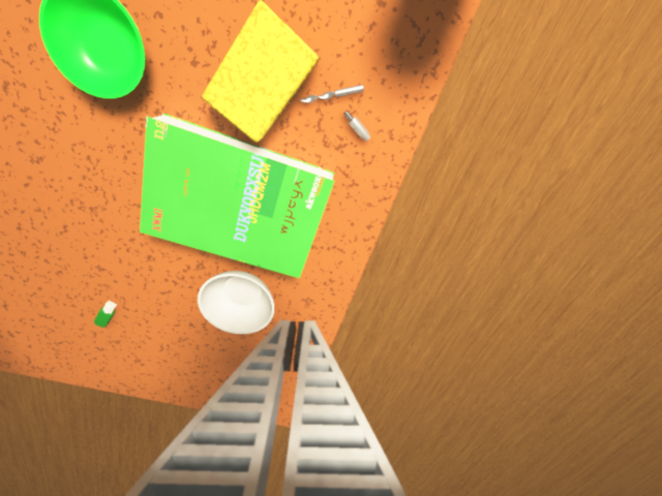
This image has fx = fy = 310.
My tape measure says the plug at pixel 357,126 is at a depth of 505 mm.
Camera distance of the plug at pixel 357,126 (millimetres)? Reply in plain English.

Measured from the camera, the plug at pixel 357,126 is 505 millimetres away.

